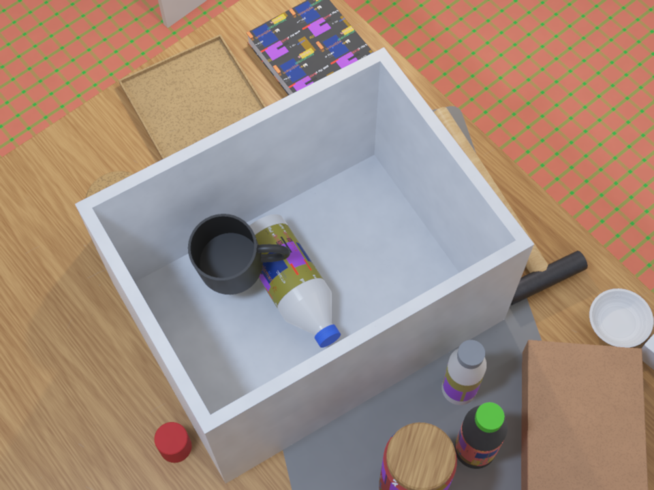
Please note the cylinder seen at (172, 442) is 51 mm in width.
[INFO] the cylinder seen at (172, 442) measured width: 51 mm
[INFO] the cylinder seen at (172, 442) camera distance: 1683 mm
